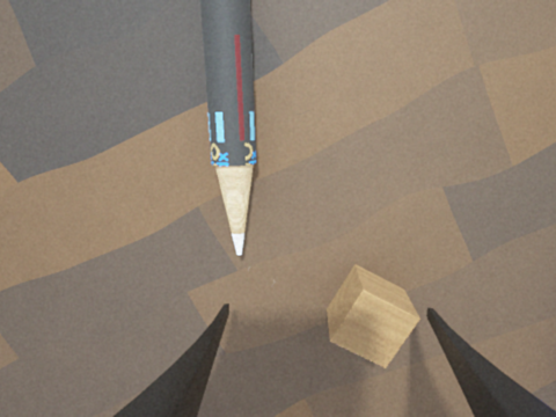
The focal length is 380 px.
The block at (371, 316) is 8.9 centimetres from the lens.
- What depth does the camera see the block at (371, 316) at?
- Depth: 8.9 centimetres.
